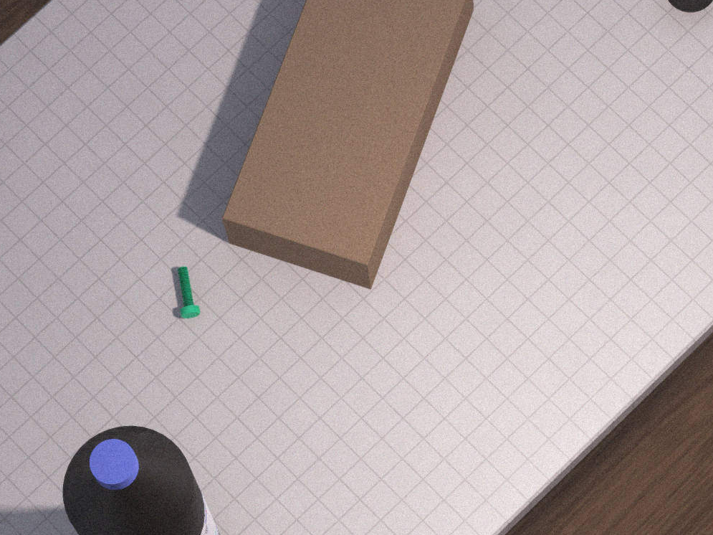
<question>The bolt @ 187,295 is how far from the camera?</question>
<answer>2.2 metres</answer>
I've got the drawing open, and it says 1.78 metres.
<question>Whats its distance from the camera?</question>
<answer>1.78 metres</answer>
